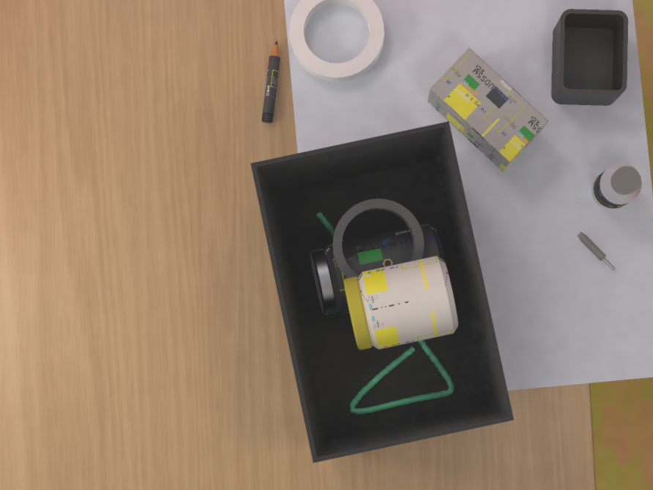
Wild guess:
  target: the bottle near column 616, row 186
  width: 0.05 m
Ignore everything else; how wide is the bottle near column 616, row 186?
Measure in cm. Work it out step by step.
Distance ~ 139.5 cm
Edge pixels: (605, 169), (627, 203)
Size in pixels = sqrt((627 - 605)**2 + (203 - 169)**2) = 40 px
Focal length ~ 1270 px
Real size = distance * size in pixels / focal length = 139.5 * 40 / 1270 = 4.4 cm
